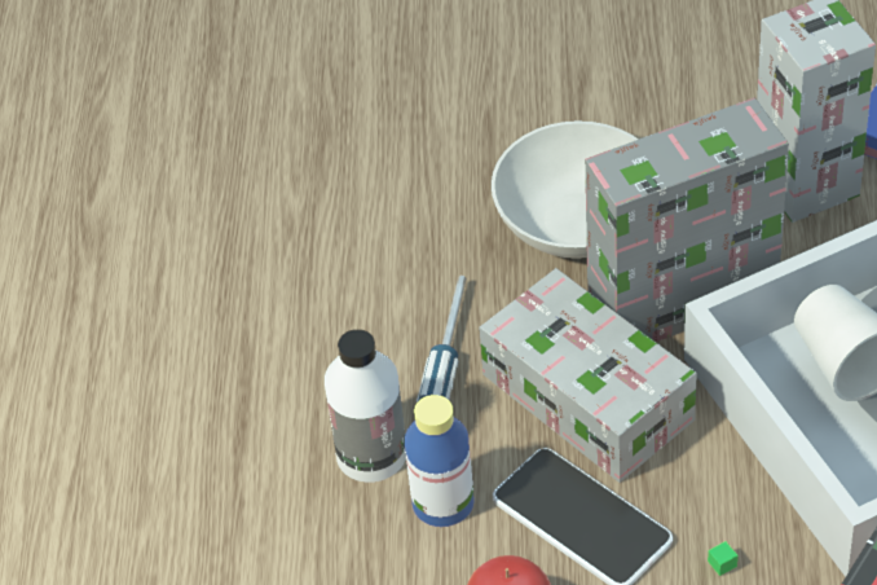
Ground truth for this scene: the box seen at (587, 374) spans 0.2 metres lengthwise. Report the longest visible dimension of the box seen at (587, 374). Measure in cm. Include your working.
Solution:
Actual size ≈ 20.0 cm (as stated)
No estimate is needed, so the answer is 20.0 cm.
